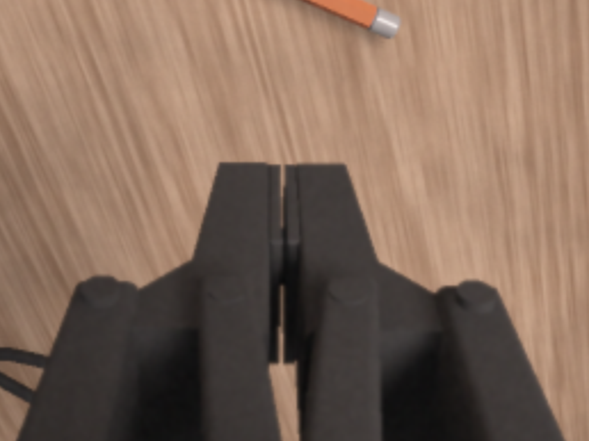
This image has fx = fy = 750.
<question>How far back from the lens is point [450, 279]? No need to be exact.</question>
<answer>~35 centimetres</answer>
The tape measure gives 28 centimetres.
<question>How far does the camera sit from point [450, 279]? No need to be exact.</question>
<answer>28 centimetres</answer>
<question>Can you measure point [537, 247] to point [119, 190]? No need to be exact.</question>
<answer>~15 centimetres</answer>
